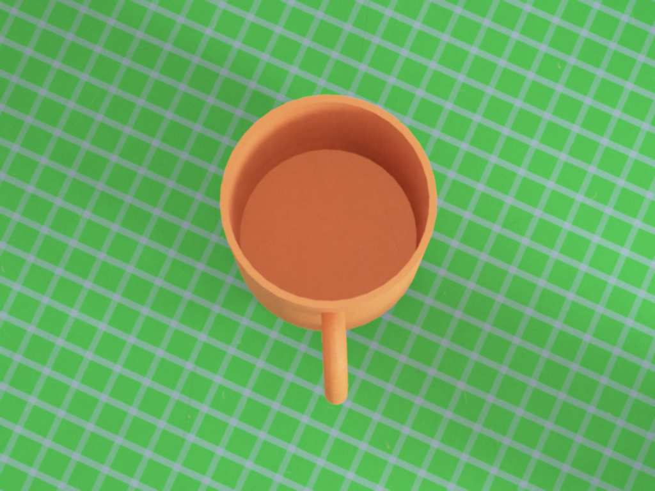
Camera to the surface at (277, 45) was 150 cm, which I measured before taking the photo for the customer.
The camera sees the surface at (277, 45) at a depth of 150 cm.
